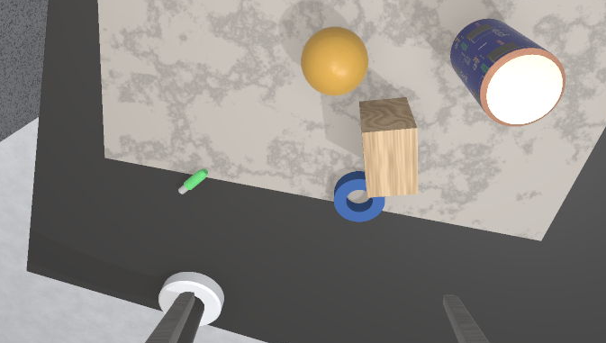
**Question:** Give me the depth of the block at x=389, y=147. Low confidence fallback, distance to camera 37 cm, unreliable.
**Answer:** I'd estimate 42.3 cm.

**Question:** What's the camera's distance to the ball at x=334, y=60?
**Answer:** Close to 40.2 cm.

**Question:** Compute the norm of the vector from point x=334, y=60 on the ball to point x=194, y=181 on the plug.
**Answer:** My estimate is 24.2 cm.

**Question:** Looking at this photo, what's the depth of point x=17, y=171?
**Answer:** Roughly 162.8 cm from the viewpoint.

